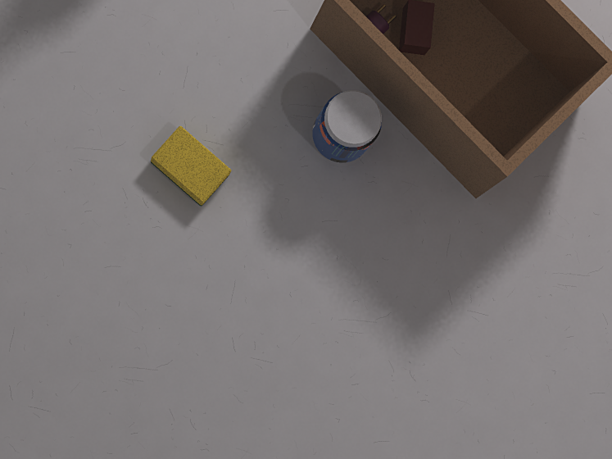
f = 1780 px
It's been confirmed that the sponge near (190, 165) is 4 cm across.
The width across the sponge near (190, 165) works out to 4 cm.
